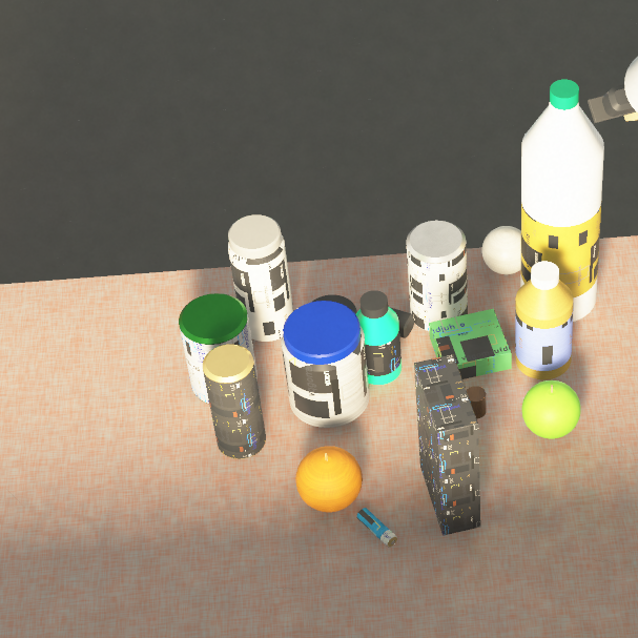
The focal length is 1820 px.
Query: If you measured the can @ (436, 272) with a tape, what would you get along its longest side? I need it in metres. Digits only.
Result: 0.11
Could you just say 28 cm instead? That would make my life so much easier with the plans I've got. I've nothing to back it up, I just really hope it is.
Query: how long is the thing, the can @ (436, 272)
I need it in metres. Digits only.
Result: 0.11
